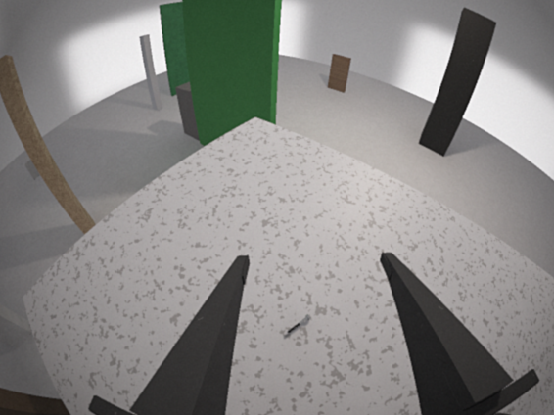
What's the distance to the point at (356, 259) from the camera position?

230 millimeters

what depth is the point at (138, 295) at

193 millimeters

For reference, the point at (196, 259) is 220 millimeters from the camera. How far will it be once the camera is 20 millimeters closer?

200 millimeters

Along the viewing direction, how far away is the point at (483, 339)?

150 millimeters

